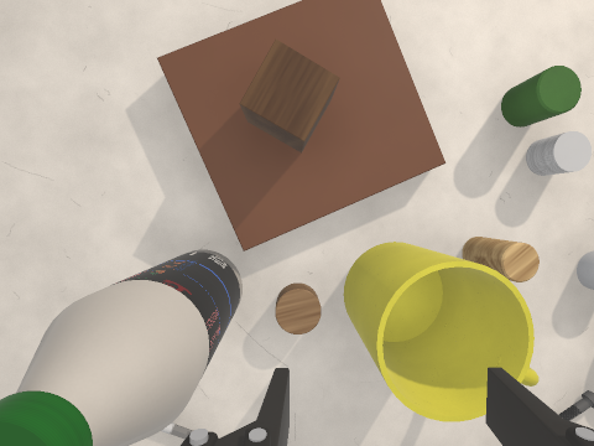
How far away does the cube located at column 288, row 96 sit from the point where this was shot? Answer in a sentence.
Its depth is about 0.207 meters.
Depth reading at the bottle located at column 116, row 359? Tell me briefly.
Approximately 0.115 meters.
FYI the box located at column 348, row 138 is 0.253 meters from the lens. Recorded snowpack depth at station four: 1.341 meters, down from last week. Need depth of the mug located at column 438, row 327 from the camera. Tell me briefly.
Depth: 0.269 meters.
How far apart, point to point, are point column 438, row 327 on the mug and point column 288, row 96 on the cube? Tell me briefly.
0.203 meters
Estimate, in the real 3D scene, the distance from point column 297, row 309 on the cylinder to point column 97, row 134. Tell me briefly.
0.199 meters
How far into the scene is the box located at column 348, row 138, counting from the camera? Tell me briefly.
0.253 meters.
